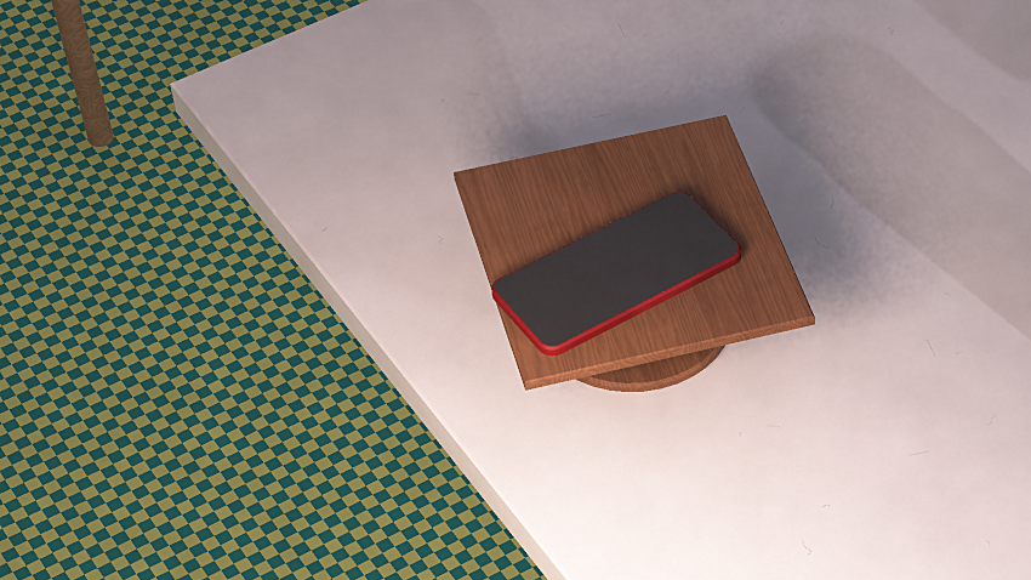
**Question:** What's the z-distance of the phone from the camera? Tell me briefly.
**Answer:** Somewhere near 1.61m.

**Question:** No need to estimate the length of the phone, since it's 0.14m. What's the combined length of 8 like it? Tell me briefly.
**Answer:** That would be 1.12m.

